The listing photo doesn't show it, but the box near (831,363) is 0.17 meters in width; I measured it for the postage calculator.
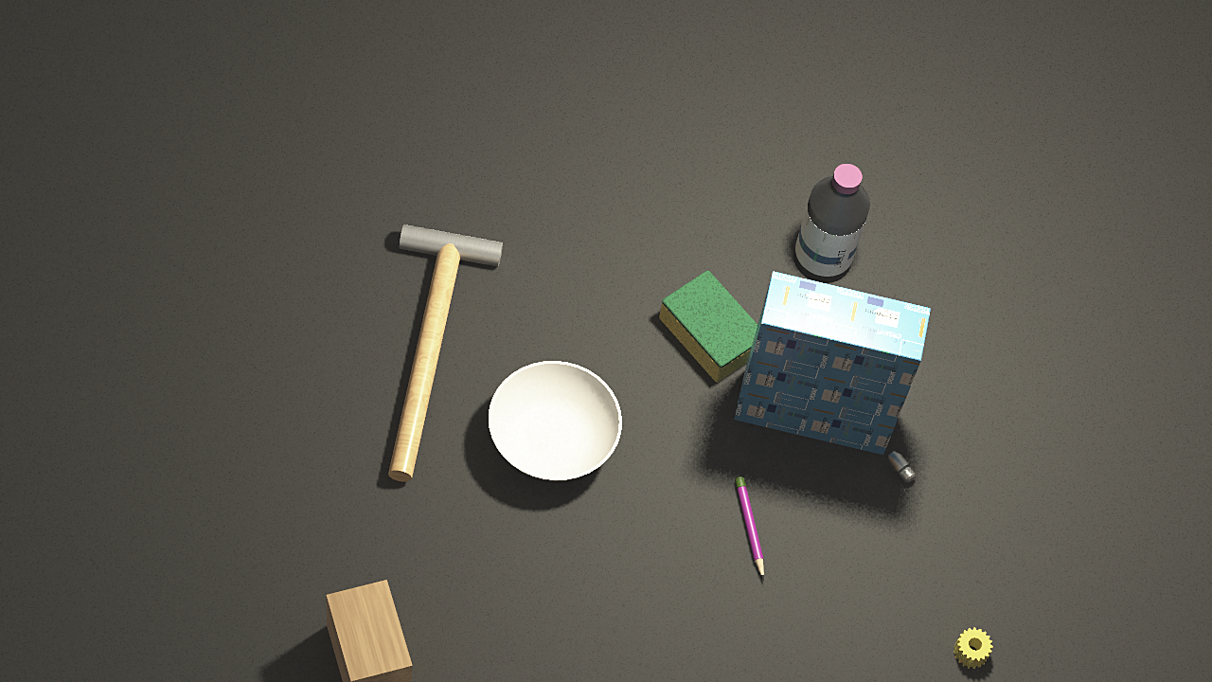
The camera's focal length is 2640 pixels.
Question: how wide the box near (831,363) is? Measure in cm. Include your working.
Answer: Physical size = 17.0 cm (your figure)
No estimate is needed, so the answer is 17.0 cm.
